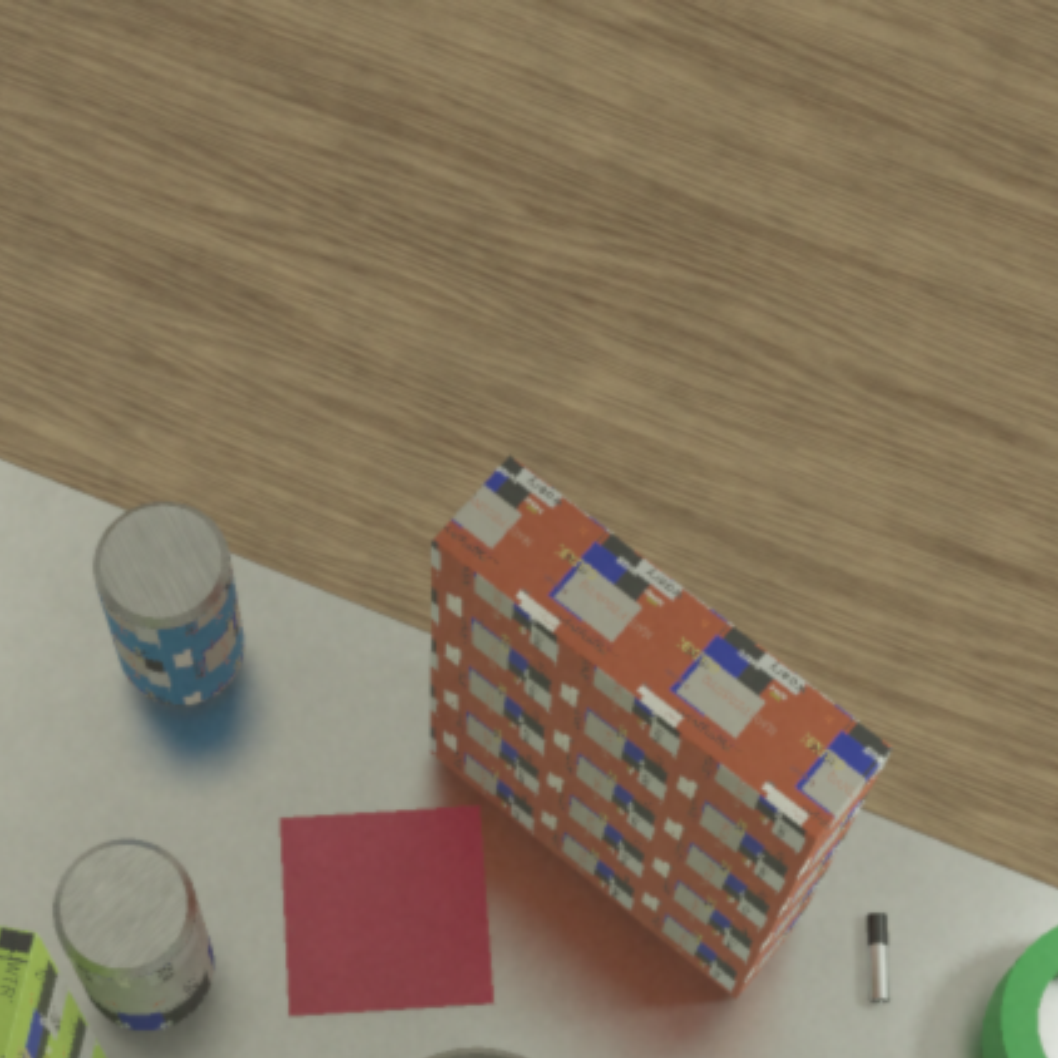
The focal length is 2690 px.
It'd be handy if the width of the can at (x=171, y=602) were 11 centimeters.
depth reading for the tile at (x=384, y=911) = 135 centimeters
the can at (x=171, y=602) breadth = 6 centimeters
